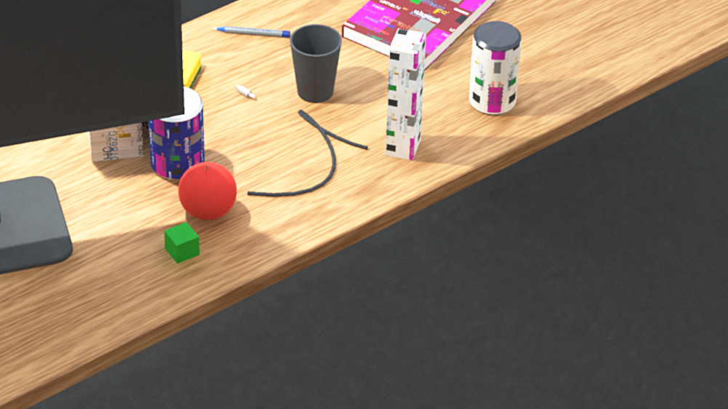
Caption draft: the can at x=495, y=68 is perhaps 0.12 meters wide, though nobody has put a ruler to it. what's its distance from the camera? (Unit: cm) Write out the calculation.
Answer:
Real span ~ 6.4 cm
Endpoints: (472, 66), (518, 69)
Apparent span = sqrt((518 - 472)**2 + (69 - 66)**2) = 46 px
Focal length ~ 2250 px
Distance = focal length * real span / apparent span = 2250 * 6.4 / 46 = 313.0 cm
